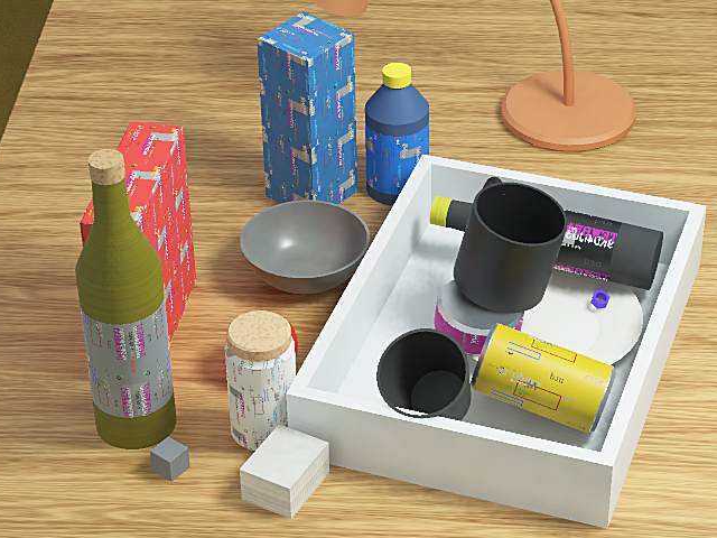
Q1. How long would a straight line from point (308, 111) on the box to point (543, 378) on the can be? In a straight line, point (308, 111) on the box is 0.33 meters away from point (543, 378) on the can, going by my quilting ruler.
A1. 0.33 meters

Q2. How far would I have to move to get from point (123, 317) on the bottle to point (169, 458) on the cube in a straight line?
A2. It comes to 0.11 meters.

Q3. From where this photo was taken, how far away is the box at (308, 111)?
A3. Depth: 1.62 meters.

